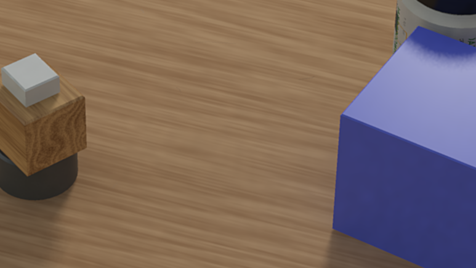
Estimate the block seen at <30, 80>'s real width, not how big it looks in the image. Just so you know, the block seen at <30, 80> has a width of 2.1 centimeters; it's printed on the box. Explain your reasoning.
True size ≈ 2.1 cm, as given
No estimate is needed, so the answer is 2.1 cm.
